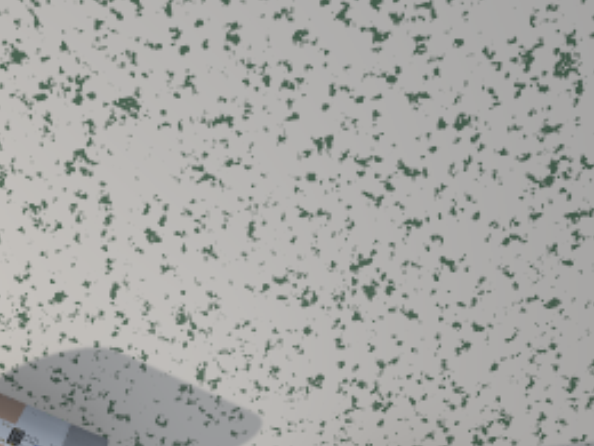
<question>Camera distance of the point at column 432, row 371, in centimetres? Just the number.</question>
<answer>26.6</answer>
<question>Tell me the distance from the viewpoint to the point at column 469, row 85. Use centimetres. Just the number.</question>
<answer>24.2</answer>
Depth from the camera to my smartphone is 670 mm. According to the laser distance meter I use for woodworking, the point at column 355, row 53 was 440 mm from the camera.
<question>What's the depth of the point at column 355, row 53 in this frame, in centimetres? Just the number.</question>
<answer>44</answer>
